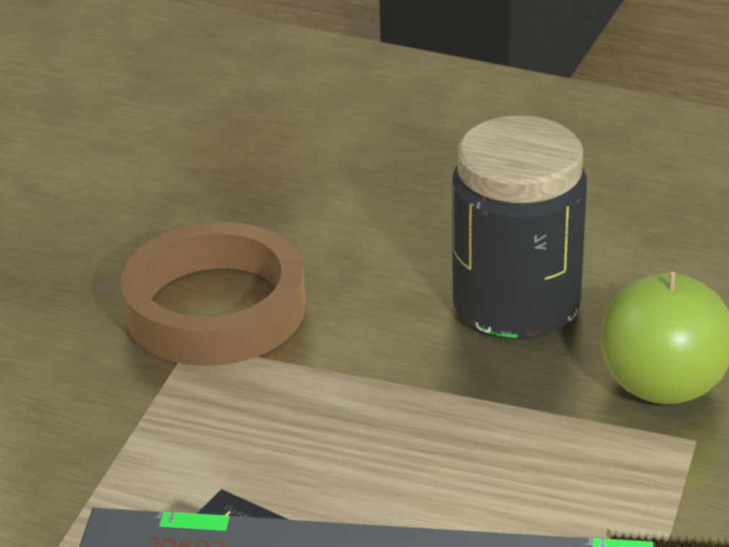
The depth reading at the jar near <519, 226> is 92.7 cm.
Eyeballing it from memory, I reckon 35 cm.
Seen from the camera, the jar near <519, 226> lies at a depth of 92.7 cm.
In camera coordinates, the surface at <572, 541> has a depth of 55.6 cm.
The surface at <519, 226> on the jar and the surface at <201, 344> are 17.8 cm apart.
